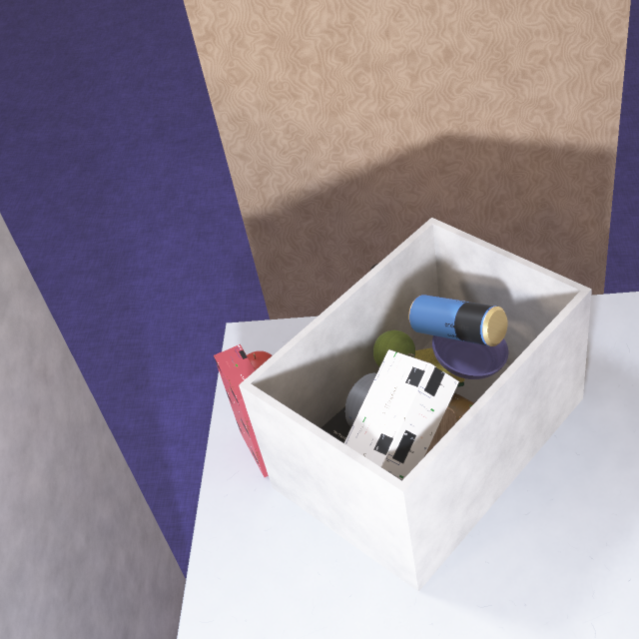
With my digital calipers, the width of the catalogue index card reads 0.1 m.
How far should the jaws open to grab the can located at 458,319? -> approximately 0.05 m
